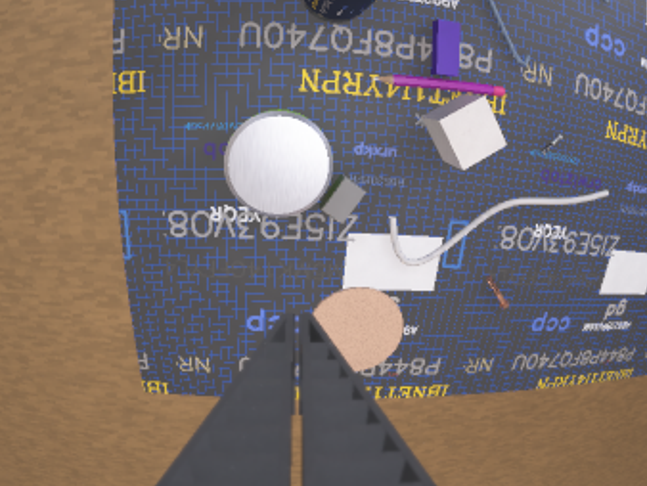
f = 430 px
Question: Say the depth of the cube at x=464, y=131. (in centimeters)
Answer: 31.7cm

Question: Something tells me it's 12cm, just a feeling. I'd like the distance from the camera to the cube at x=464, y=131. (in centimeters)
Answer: 31.7cm

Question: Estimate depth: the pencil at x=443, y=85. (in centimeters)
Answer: 33.8cm

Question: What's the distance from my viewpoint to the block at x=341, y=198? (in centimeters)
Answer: 35.1cm

